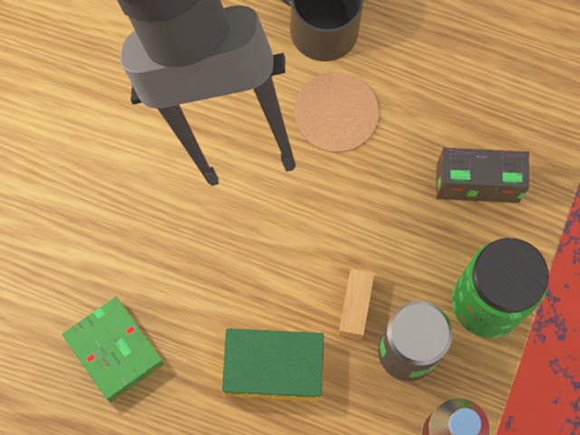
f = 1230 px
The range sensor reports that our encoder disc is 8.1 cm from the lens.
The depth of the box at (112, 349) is 131.7 cm.
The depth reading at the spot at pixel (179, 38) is 85.3 cm.
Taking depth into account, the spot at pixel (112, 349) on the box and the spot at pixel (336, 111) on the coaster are 37.5 cm apart.
